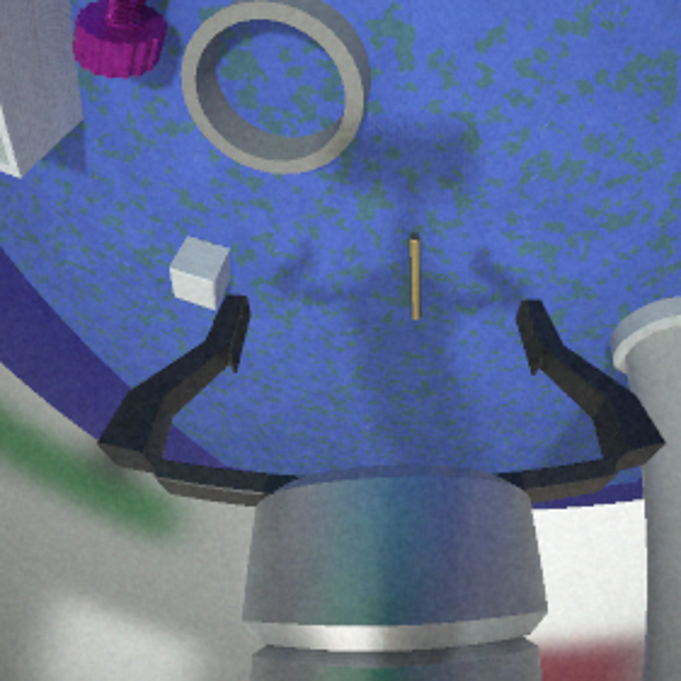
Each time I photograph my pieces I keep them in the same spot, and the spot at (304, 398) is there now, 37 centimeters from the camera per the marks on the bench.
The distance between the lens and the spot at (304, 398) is 37 centimeters.
